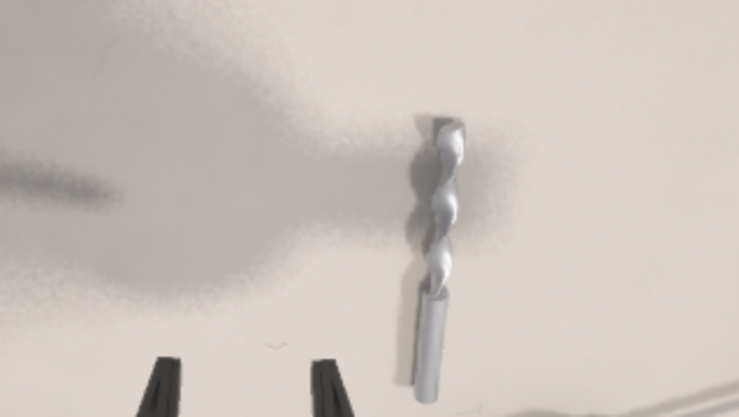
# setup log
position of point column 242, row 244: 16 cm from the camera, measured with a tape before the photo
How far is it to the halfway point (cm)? It works out to 8 cm.
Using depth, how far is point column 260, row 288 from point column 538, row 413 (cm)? It comes to 6.3 cm.
